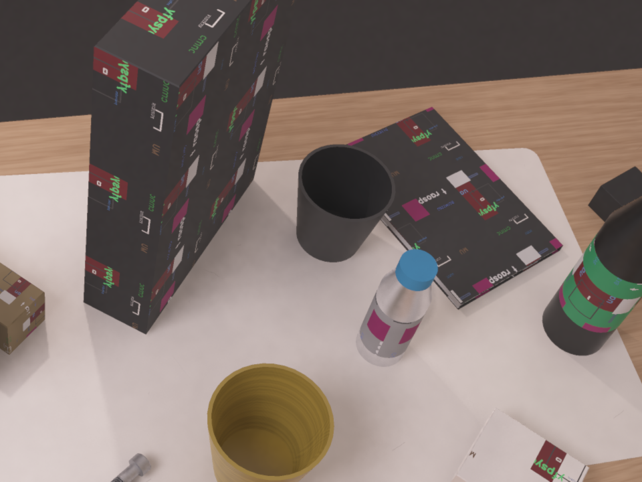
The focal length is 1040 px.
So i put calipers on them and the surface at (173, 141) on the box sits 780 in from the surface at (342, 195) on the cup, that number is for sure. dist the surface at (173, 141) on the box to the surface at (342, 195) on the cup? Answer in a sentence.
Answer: Roughly 12 in. The 780 in figure must have the wrong number or unit.
